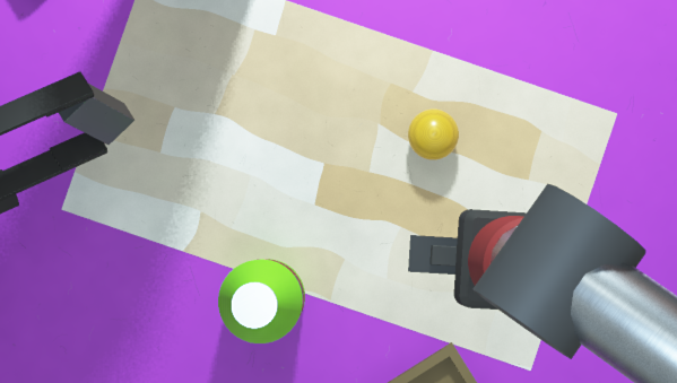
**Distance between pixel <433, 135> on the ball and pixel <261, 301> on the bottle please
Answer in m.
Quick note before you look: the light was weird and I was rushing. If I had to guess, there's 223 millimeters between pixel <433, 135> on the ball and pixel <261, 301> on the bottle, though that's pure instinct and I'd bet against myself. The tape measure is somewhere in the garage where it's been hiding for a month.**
0.259 meters

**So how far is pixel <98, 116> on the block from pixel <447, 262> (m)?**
0.36 meters

